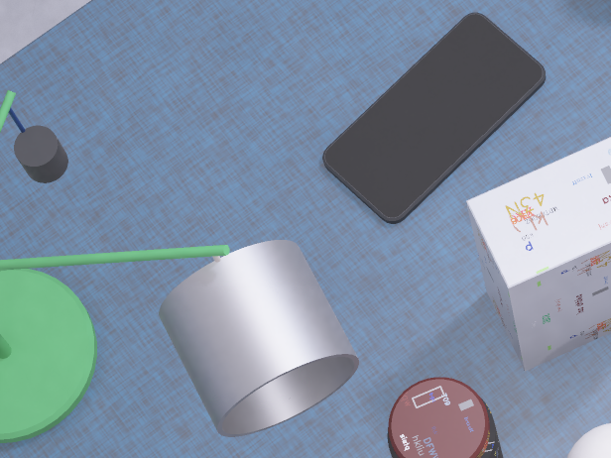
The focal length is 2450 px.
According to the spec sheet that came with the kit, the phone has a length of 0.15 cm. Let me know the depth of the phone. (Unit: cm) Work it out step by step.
0.15 cm can't be right, so I'll go by the picture.
True size ≈ 14.8 cm
Edges: (355, 193), (513, 40)
Size in the image = sqrt((513 - 355)^2 + (193 - 40)^2) = 220 px
Depth = focal length * true size / size in the image = 2450 * 14.8 / 220 = 164.8 cm
